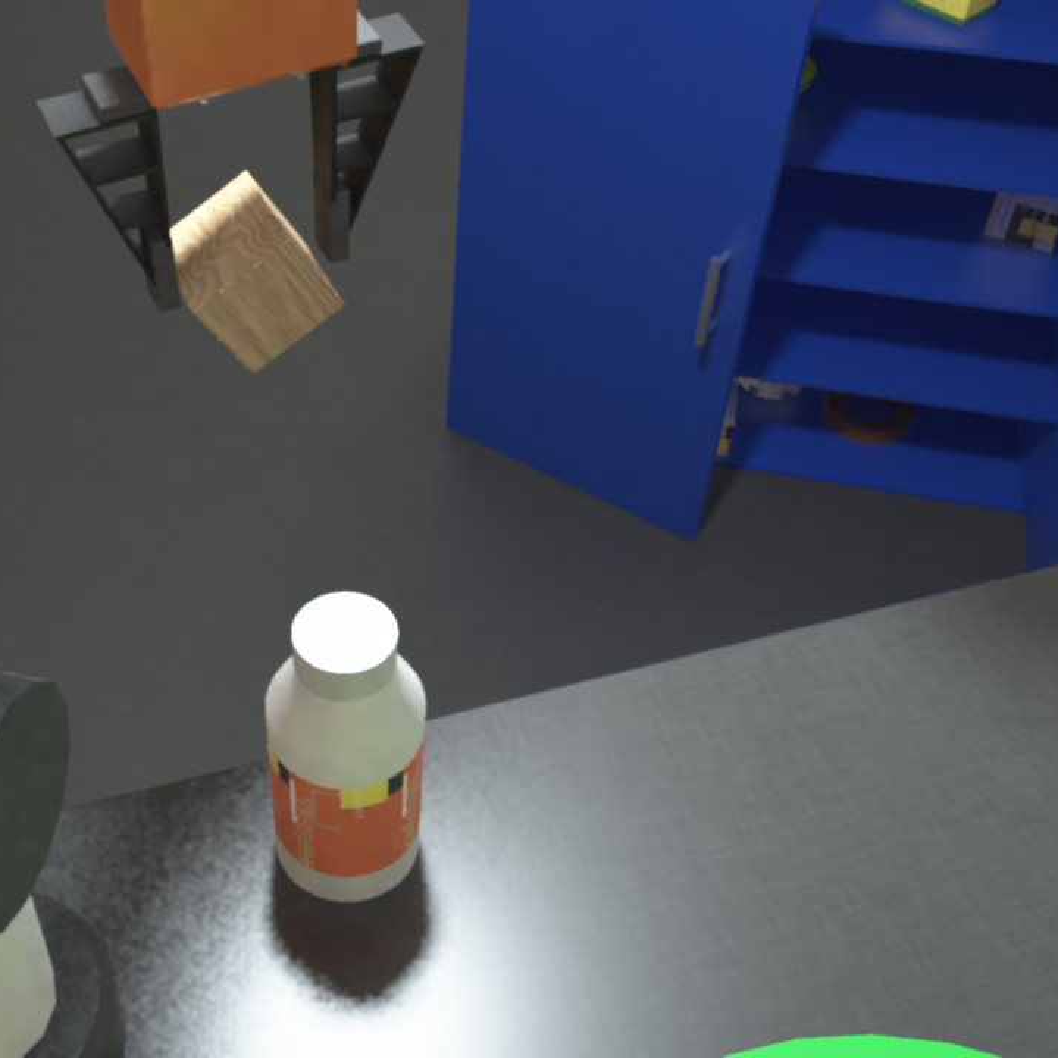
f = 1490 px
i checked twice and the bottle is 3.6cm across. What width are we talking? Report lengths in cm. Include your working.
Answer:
Real size = 3.6 cm (as stated)
Answer: 3.6 cm
